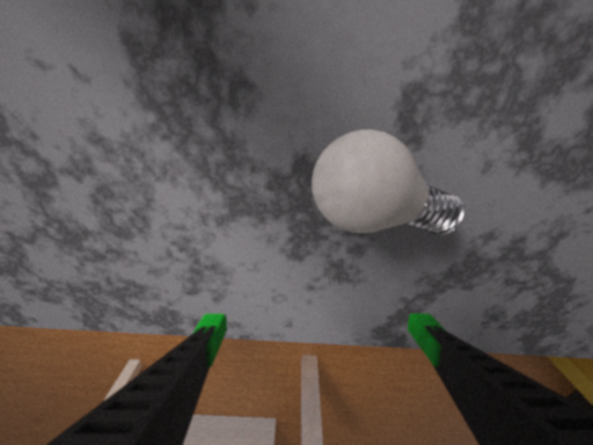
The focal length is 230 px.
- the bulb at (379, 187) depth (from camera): 103 mm.
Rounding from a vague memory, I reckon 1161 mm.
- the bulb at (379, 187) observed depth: 103 mm.
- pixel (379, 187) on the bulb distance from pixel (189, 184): 129 mm.
